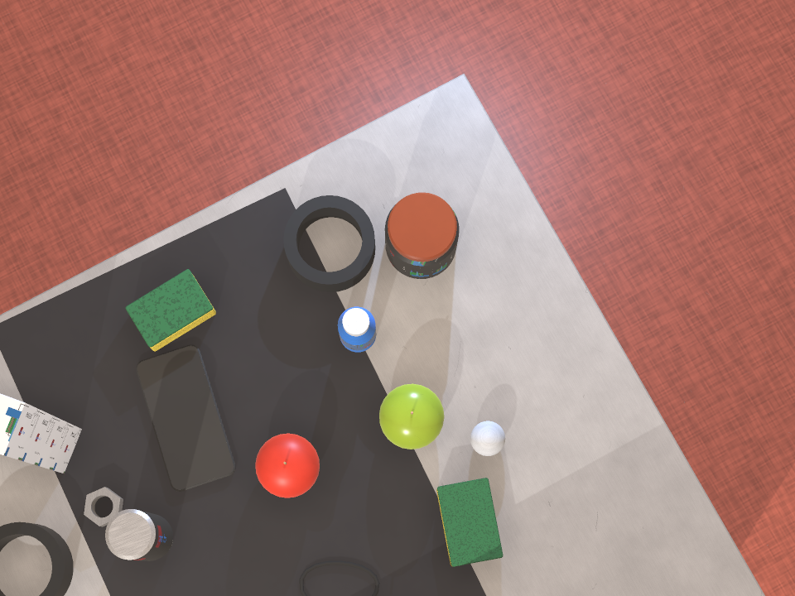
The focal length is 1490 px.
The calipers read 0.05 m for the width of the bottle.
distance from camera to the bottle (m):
1.98
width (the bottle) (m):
0.05
